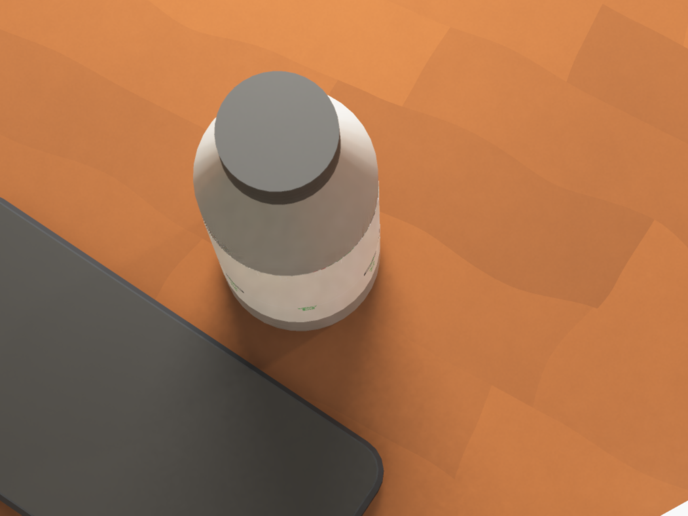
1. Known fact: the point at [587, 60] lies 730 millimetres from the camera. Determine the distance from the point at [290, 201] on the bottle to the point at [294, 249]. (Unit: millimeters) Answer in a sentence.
I get 29 millimetres.
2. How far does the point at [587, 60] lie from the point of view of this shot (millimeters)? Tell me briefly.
730 millimetres.
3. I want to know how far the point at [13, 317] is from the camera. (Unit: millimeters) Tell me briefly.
705 millimetres from the camera.
